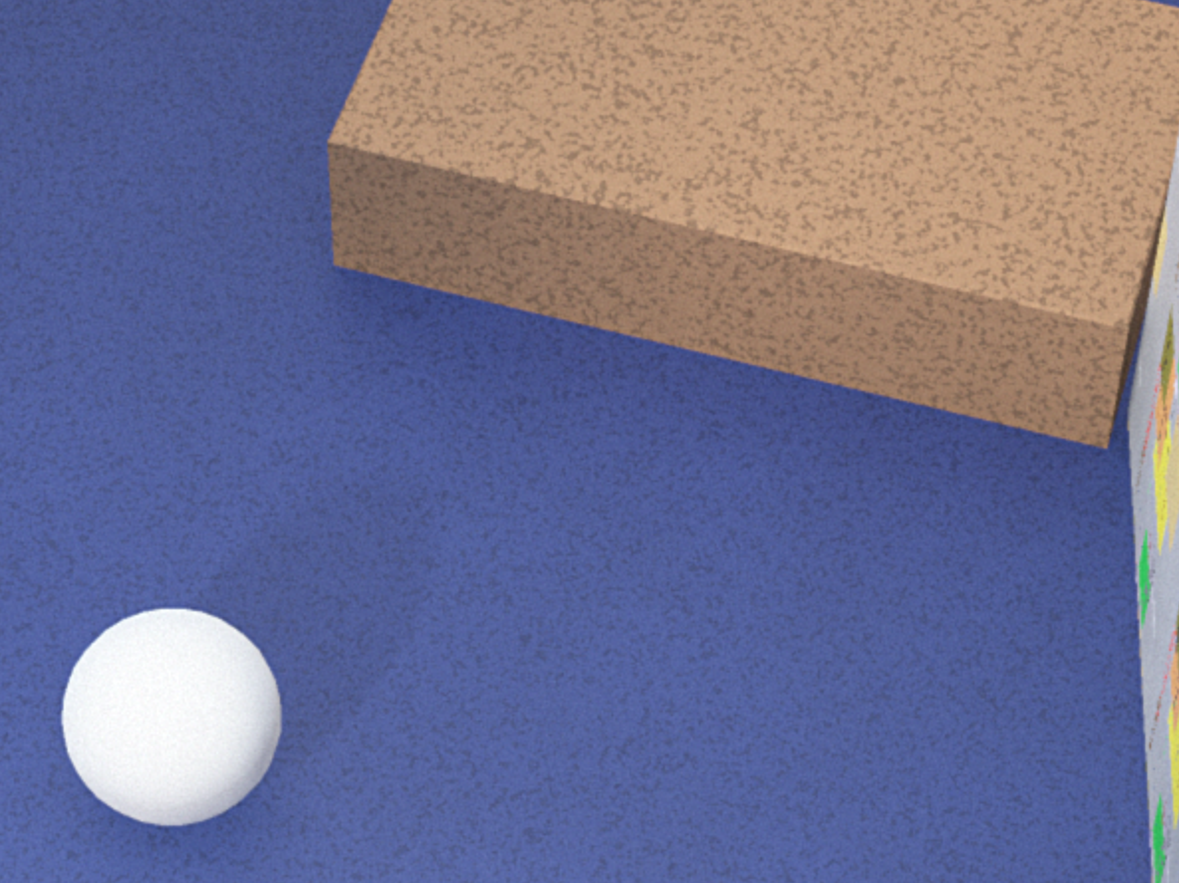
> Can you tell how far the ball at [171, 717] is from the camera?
42.6 inches.
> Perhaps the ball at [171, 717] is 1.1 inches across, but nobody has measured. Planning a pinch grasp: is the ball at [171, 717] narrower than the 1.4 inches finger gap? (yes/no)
No.
